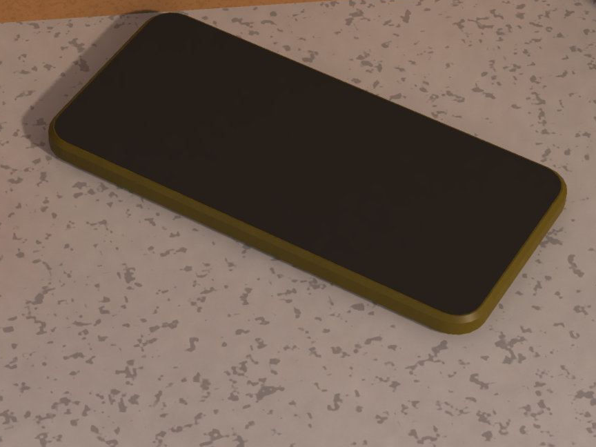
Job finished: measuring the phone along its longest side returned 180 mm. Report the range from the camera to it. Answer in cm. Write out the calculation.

True span ~ 18.0 cm (from the question)
Opposite edges: (99, 70), (525, 263)
Span in the image = sqrt((525 - 99)**2 + (263 - 70)**2) = 468 px
Focal length ~ 2290 px
Distance from the camera = focal length * true span / span in the image = 2290 * 18.0 / 468 = 88.1 cm
